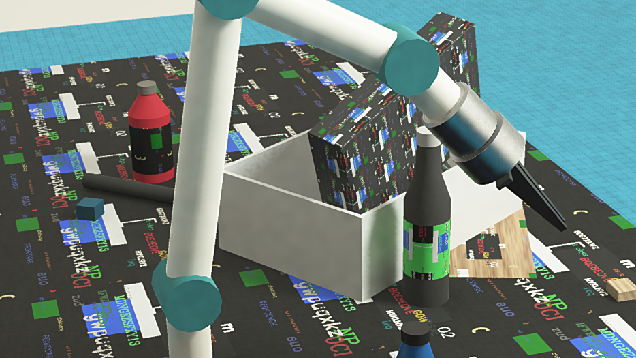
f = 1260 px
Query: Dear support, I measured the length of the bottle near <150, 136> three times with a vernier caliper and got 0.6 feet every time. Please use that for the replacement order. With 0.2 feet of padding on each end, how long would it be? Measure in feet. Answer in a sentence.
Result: It works out to 1 foot.
